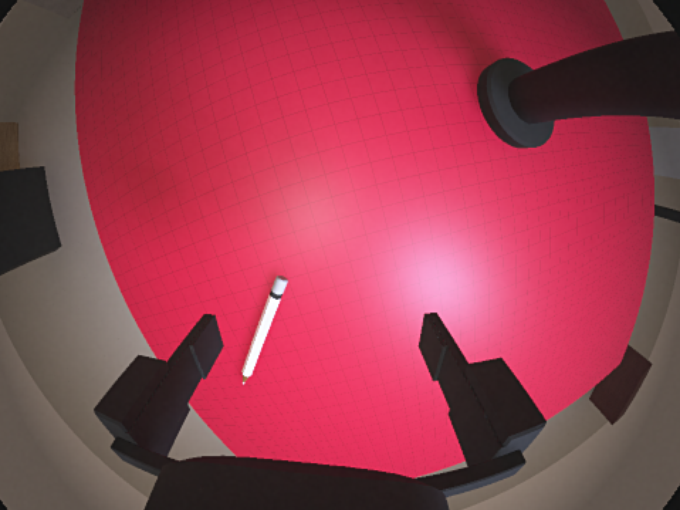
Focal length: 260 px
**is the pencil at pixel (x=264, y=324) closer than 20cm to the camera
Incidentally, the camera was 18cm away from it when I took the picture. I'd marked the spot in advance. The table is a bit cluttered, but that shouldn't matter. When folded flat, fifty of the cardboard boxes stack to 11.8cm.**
yes

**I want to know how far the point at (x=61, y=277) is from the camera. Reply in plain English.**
The depth is 76.8cm.

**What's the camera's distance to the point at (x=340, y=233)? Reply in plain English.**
17.2cm from the camera.

